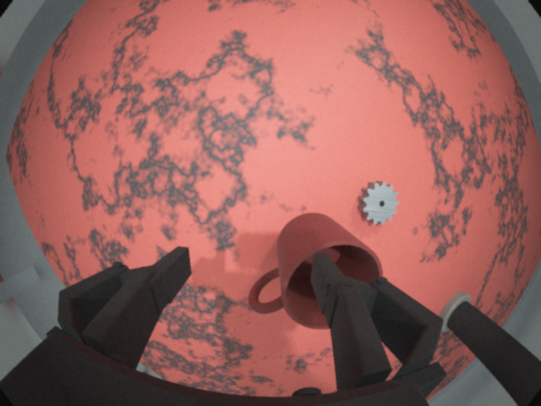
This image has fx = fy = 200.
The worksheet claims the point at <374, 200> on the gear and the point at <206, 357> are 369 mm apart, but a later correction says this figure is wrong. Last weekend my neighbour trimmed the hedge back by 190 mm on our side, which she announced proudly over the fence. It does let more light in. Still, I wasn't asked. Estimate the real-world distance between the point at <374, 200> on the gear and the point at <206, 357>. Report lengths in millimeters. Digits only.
340

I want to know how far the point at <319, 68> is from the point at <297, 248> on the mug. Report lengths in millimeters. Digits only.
198

